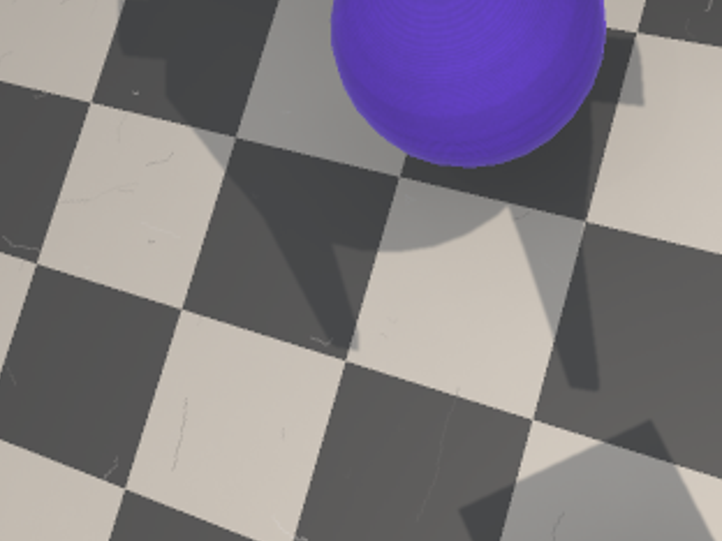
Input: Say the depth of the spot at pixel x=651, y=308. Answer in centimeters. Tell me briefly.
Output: Seen from the camera, the spot at pixel x=651, y=308 lies at a depth of 17 centimetres.
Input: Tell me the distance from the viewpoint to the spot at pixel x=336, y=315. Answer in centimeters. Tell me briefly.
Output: The distance between the lens and the spot at pixel x=336, y=315 is 19 centimetres.
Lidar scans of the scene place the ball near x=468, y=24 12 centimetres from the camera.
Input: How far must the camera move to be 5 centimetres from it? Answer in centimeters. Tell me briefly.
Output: It works out to 7 centimetres.
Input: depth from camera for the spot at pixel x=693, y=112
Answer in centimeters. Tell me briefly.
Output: The camera sees the spot at pixel x=693, y=112 at a depth of 15 centimetres.
